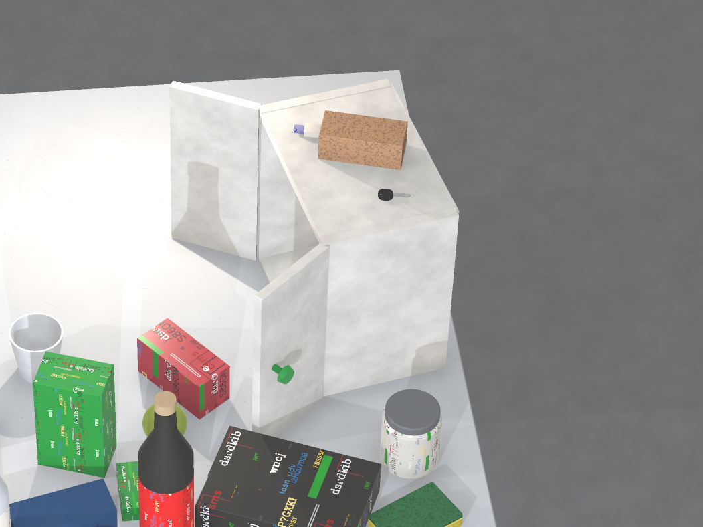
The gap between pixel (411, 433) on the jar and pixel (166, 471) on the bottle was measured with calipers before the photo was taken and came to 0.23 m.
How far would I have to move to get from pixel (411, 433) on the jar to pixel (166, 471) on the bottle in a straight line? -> 0.23 m
